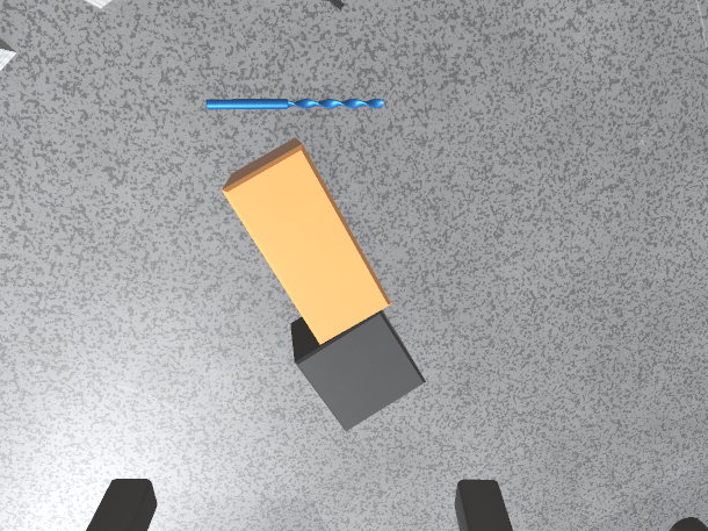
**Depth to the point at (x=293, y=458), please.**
~204 millimeters

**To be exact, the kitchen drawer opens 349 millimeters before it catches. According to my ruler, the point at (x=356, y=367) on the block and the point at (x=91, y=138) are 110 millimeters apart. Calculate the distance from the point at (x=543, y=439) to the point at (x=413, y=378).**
~95 millimeters

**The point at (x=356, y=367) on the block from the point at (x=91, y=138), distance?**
110 millimeters

